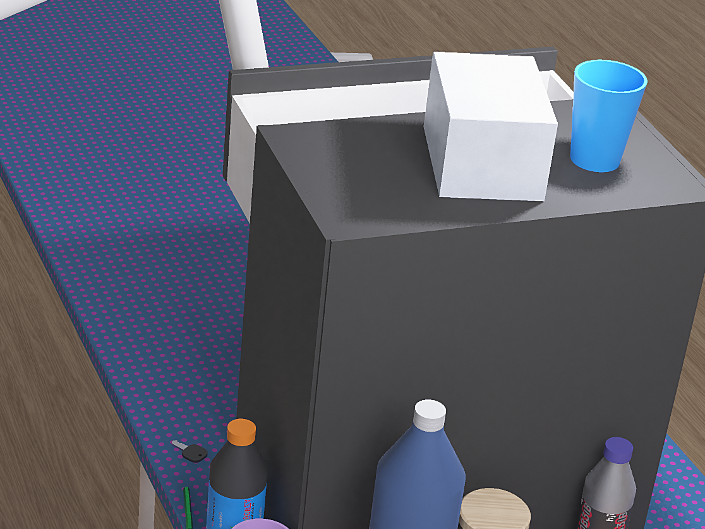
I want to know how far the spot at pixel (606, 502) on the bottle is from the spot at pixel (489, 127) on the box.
46 centimeters

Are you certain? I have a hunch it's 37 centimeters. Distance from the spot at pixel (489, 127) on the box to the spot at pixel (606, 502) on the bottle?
46 centimeters

